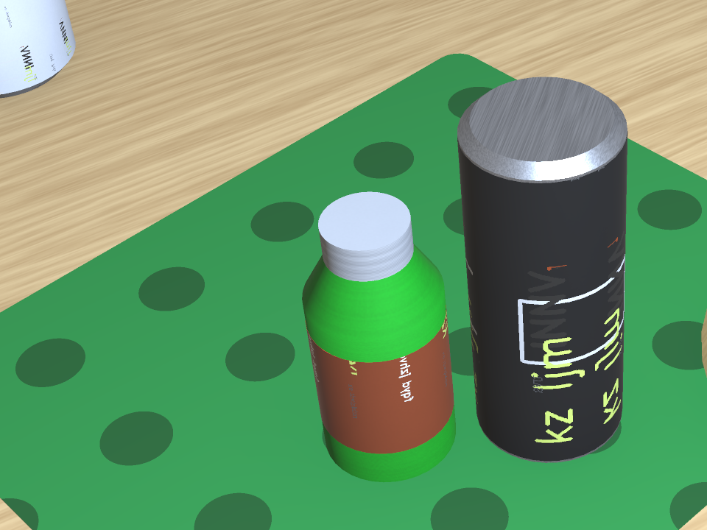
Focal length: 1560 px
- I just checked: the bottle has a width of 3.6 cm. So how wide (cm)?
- 3.6 cm
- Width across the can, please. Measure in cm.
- 4 cm
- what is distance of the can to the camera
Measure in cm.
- 37.7 cm
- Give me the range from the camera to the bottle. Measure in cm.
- 39.1 cm
